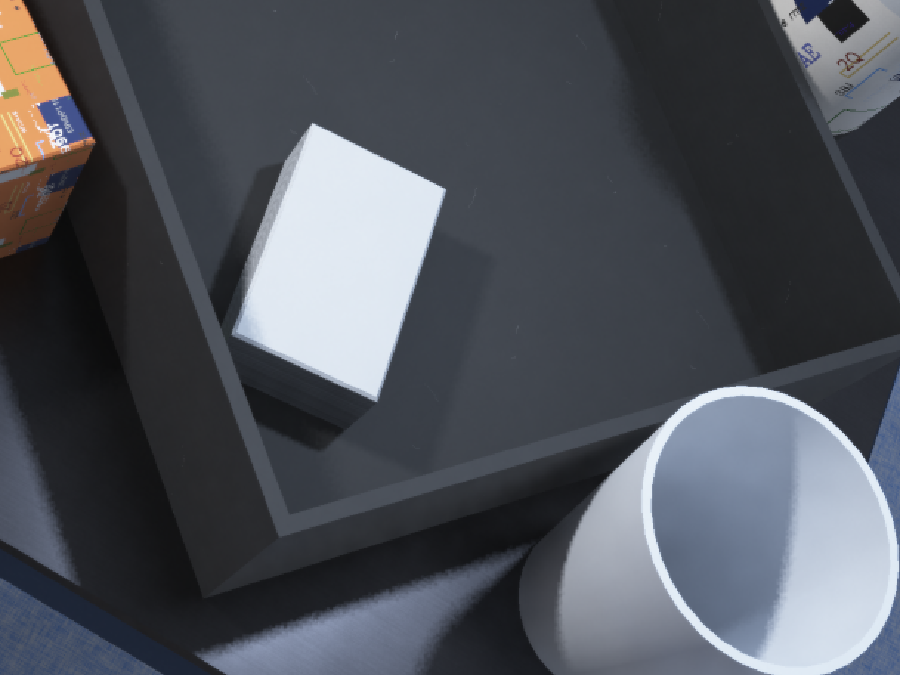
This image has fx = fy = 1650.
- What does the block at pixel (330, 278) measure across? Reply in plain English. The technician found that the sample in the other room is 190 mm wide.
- 55 mm or so.
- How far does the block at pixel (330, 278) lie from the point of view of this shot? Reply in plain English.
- The block at pixel (330, 278) sits about 550 mm away.
